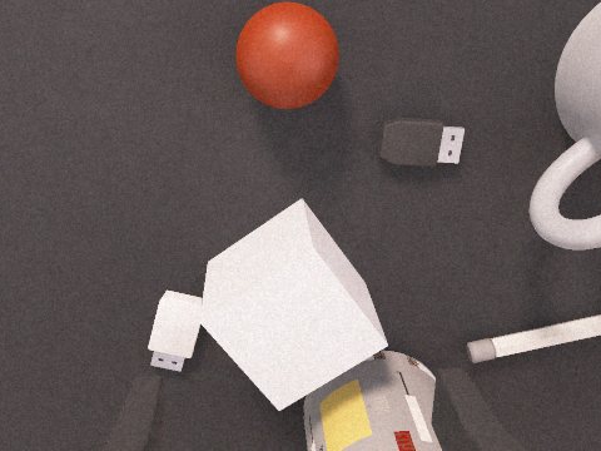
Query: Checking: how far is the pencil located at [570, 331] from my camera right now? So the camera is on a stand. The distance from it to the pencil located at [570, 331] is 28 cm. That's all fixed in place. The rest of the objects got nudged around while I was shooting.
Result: The range from the camera to the pencil located at [570, 331] is 28 cm.
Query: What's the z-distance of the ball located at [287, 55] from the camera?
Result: The camera sees the ball located at [287, 55] at a depth of 19.9 cm.
